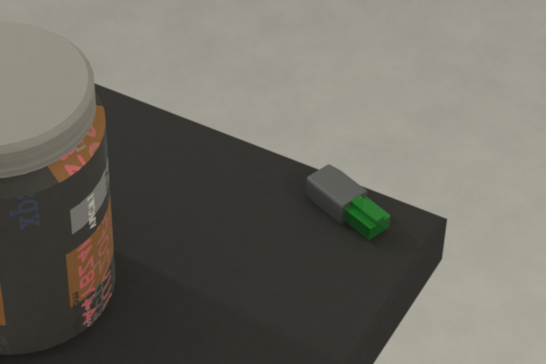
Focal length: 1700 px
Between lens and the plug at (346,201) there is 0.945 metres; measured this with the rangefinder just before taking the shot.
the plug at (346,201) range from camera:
0.945 metres
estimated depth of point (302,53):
2.8 metres
